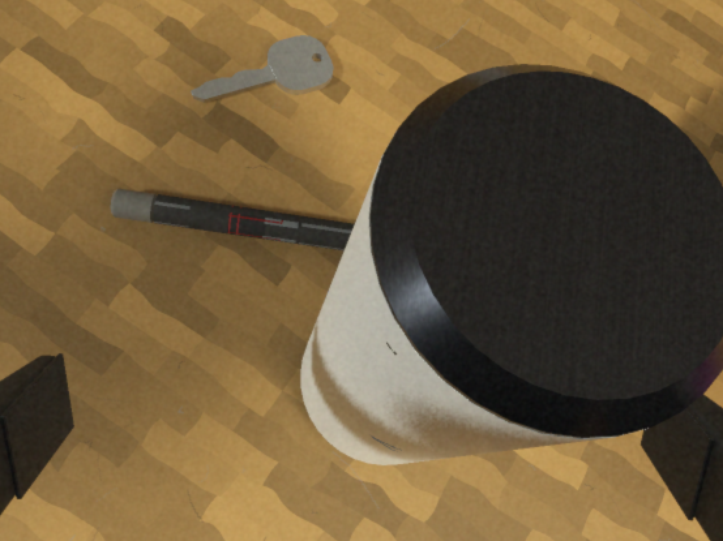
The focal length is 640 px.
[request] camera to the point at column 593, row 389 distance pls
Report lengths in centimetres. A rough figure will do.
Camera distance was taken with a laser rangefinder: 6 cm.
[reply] 6 cm, going by the figure you gave.
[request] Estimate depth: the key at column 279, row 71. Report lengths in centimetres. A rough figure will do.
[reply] It's 19 cm away.
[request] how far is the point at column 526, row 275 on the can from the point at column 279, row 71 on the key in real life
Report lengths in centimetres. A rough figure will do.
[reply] I get 14 cm.
